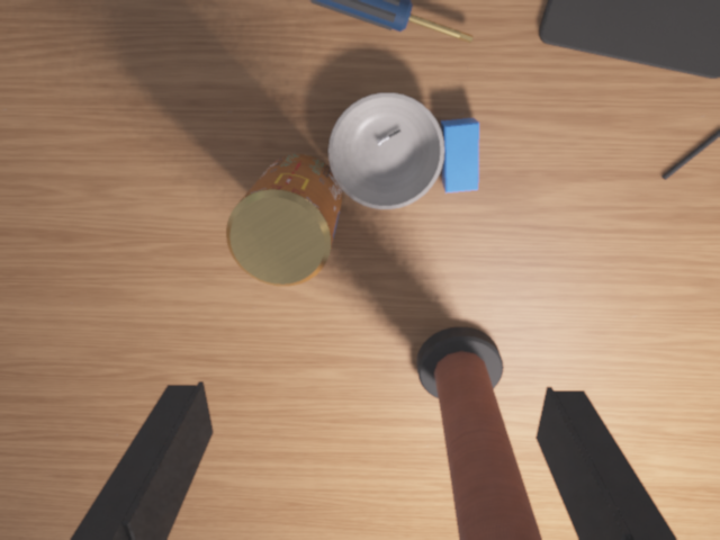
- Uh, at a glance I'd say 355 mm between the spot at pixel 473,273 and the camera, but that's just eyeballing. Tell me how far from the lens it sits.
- 439 mm
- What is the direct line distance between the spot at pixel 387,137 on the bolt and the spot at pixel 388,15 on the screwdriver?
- 90 mm
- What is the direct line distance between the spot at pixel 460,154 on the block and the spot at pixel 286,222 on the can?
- 157 mm
